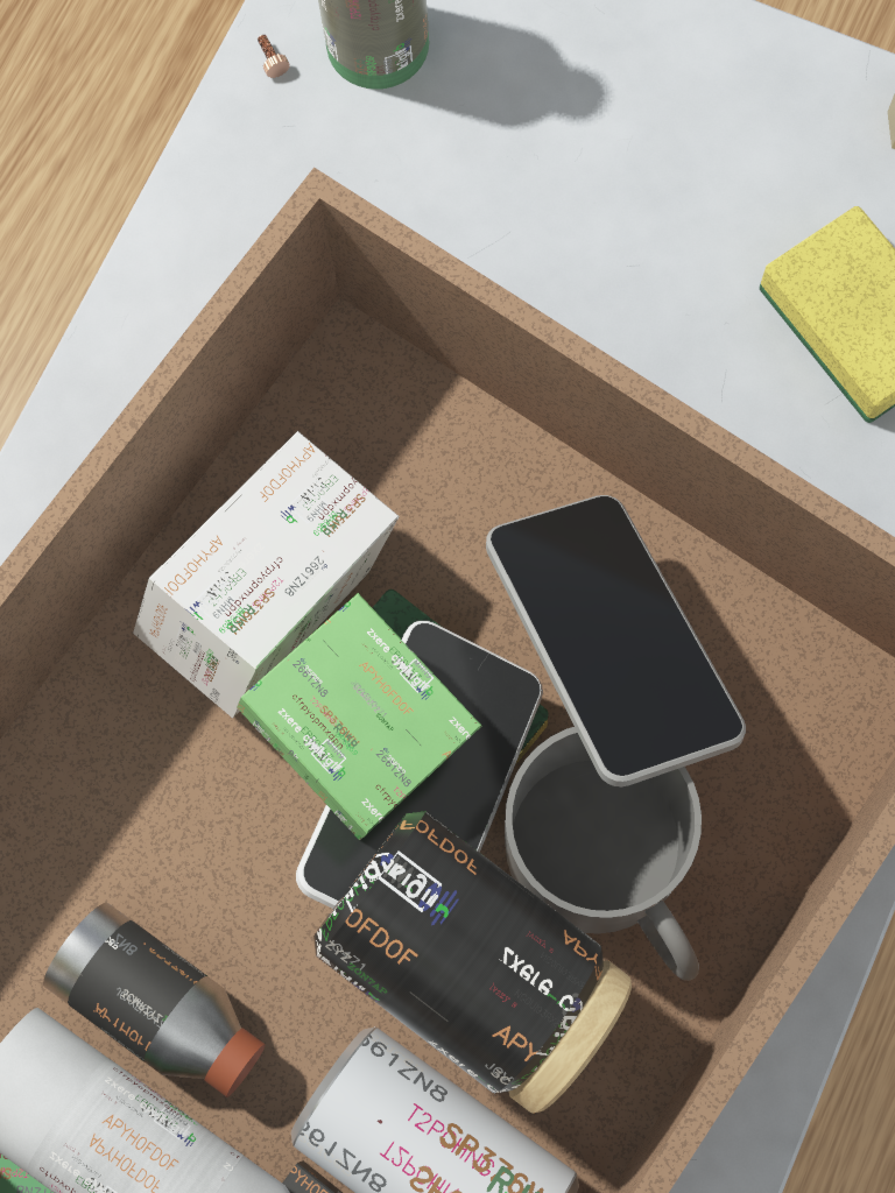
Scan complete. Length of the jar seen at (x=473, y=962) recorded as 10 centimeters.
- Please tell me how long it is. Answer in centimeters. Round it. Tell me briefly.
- 10 centimeters.
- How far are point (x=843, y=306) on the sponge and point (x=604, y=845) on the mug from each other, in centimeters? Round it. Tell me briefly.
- 25 centimeters
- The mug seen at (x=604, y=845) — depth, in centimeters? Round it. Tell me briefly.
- Depth: 77 centimeters.
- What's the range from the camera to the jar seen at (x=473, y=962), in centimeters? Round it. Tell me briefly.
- 64 centimeters from the camera.
